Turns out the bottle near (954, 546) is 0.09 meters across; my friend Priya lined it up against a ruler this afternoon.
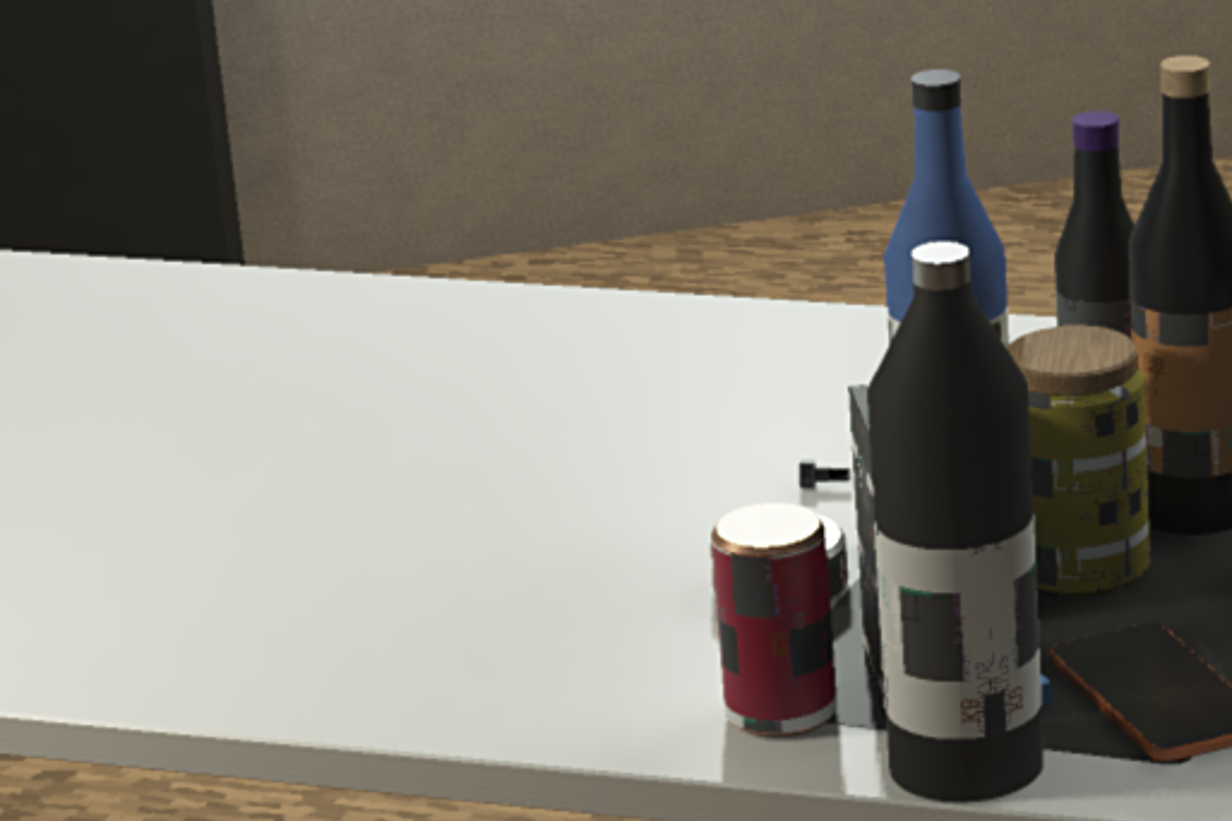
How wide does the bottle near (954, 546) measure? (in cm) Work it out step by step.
Real size ≈ 9.0 cm (your figure)
No estimate is needed, so the answer is 9.0 cm.
